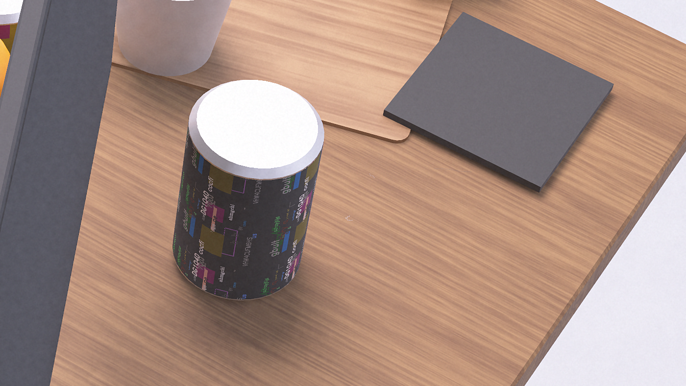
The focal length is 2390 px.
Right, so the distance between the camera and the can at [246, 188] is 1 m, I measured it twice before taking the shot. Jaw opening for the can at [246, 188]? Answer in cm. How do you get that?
Distance from the camera ≈ 100.0 cm (your figure)
Edge pixels: (181, 181), (312, 198)
Span in the image = √((312 - 181)² + (198 - 181)²) = 132 px
True span = distance from the camera · span in the image / focal length = 100.0 · 132 / 2390 = 5.5 cm
